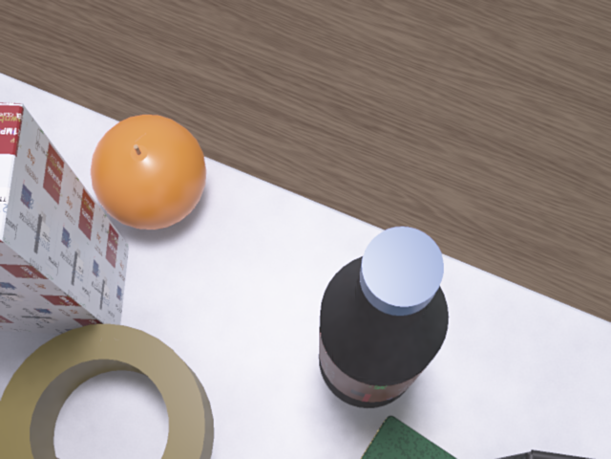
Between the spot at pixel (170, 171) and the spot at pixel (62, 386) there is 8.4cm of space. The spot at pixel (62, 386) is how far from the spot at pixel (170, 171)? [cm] 8.4cm.
